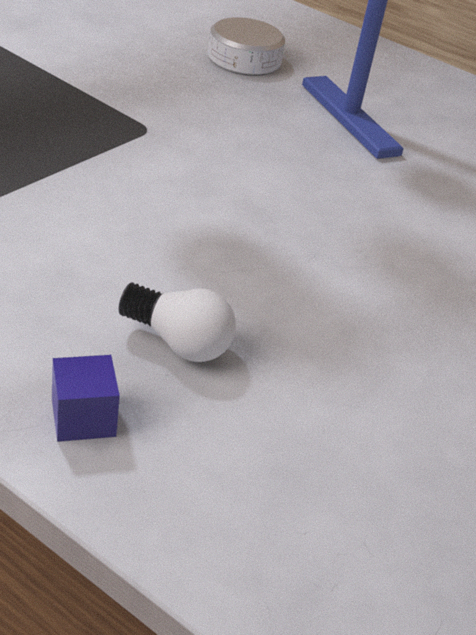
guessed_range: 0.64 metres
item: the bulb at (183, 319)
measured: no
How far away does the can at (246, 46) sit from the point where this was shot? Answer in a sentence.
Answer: The depth of the can at (246, 46) is 0.99 metres.
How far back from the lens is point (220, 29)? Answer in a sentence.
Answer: The range from the camera to point (220, 29) is 1.013 metres.
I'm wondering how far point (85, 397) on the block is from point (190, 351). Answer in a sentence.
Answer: Point (85, 397) on the block and point (190, 351) are 0.094 metres apart.
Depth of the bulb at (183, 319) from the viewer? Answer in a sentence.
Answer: Relative to the camera, the bulb at (183, 319) sits at a depth of 0.612 metres.
